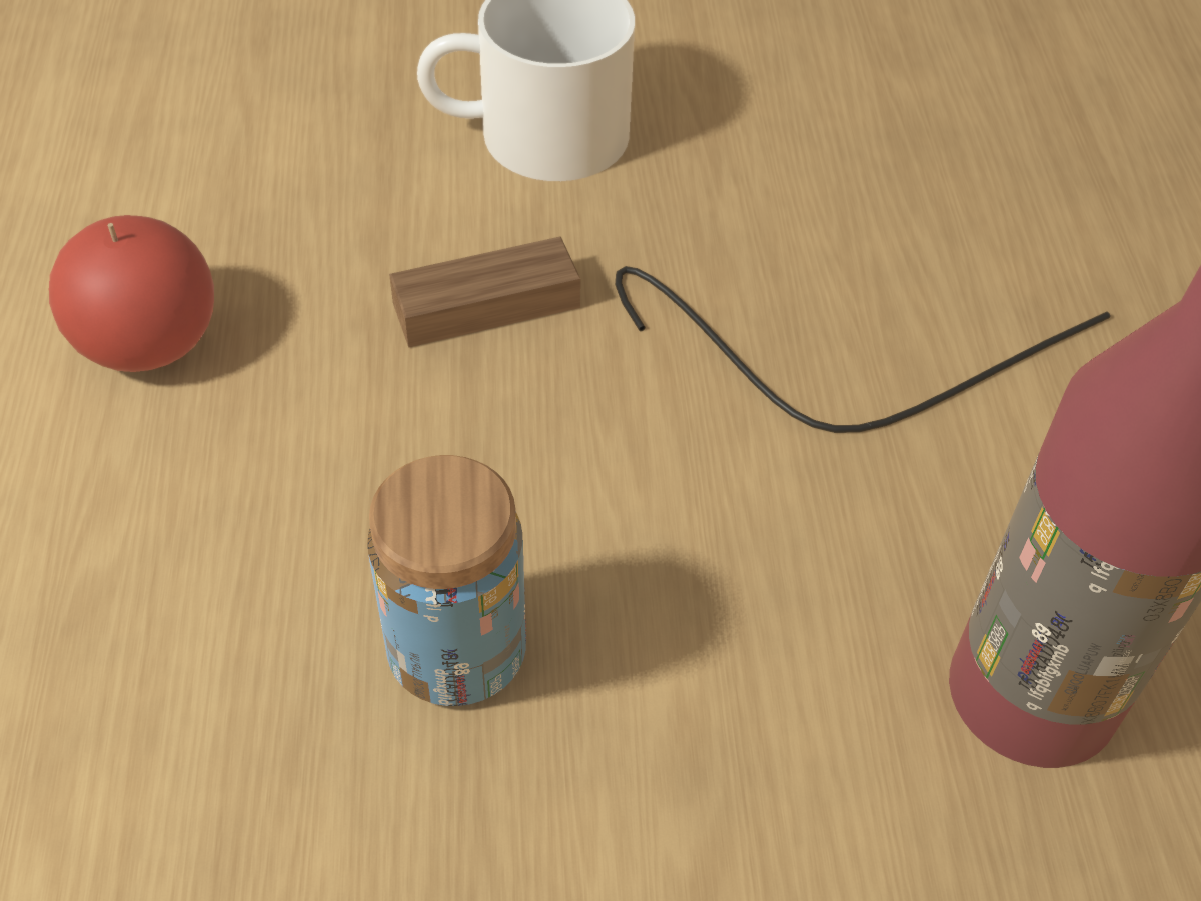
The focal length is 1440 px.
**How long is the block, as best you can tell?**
9.8 centimetres

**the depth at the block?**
75.9 centimetres

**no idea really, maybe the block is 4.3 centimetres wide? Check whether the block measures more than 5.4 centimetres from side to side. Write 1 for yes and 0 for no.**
0

